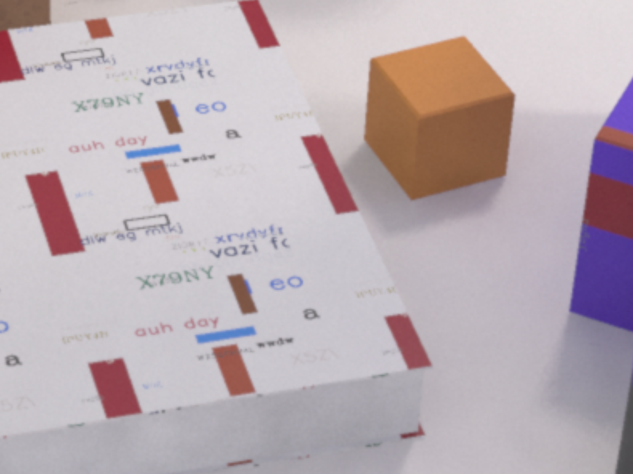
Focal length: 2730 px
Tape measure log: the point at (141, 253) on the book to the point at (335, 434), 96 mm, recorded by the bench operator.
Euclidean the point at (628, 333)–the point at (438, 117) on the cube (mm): 110
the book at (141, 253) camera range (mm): 964
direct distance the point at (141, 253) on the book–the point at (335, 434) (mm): 96
